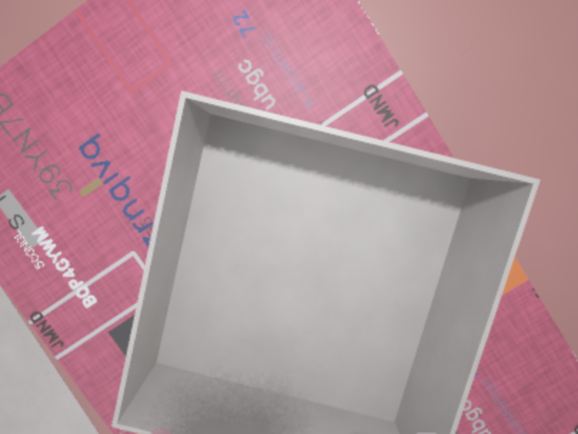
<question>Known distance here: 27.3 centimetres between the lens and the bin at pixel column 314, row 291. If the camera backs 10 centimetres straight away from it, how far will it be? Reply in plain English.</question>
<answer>It works out to 37.3 centimetres.</answer>
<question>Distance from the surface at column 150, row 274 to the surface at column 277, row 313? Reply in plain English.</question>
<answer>9.8 centimetres</answer>
